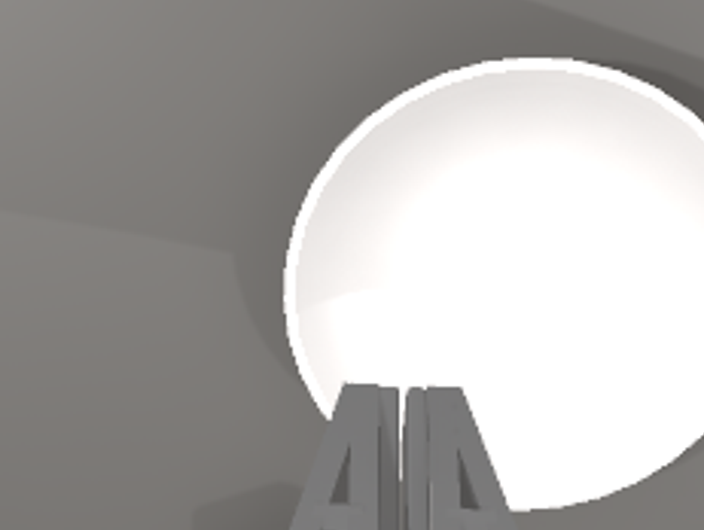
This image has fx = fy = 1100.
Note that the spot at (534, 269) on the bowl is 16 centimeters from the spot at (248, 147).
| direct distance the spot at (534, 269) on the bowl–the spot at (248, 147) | 16 centimeters |
